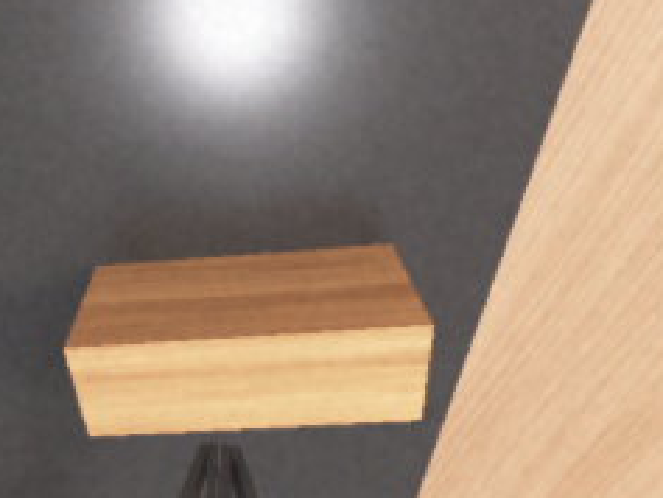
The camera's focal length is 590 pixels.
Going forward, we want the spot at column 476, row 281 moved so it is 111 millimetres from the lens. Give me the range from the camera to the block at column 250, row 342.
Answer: 168 millimetres
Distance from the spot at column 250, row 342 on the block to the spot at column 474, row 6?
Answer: 115 millimetres
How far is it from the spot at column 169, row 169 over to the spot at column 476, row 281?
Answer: 119 millimetres
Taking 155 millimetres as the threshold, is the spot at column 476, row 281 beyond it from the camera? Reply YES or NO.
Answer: YES
